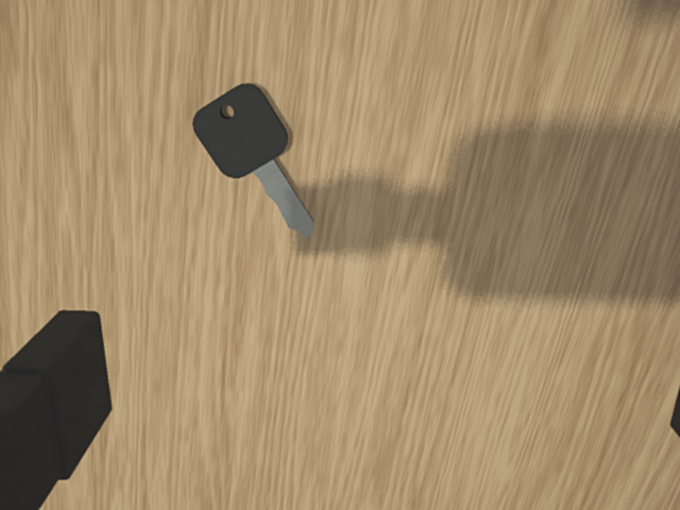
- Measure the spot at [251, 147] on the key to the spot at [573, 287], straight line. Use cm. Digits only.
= 11.4
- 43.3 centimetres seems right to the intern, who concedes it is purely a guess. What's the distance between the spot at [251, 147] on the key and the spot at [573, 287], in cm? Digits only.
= 11.4
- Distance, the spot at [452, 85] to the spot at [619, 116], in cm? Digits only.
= 5.1
